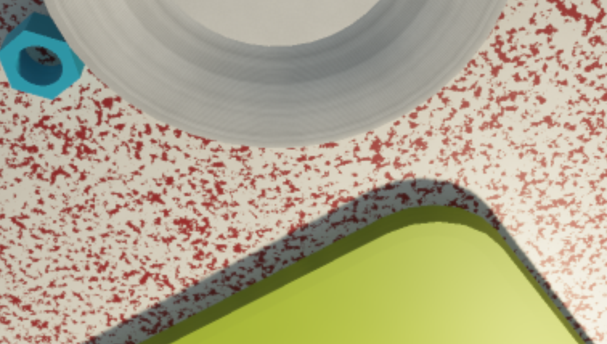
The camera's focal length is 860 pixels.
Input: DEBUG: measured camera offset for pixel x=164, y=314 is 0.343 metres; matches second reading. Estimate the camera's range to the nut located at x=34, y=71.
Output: The camera is 0.265 metres from the nut located at x=34, y=71.
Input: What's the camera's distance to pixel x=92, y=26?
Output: It's 0.246 metres away.
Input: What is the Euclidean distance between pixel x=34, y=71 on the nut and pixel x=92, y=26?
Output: 0.032 metres
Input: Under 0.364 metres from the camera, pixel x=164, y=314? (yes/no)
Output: yes
